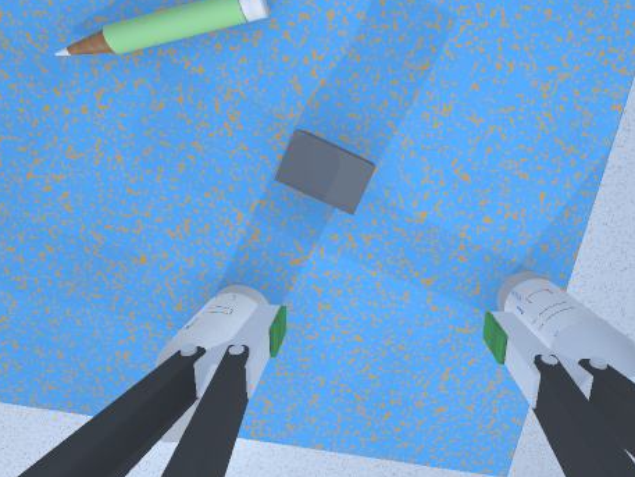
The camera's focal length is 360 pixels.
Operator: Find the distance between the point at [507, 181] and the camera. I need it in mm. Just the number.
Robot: 235
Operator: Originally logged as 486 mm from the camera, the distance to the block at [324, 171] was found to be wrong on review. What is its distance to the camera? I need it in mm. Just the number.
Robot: 204
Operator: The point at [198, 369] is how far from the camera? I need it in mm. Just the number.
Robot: 116
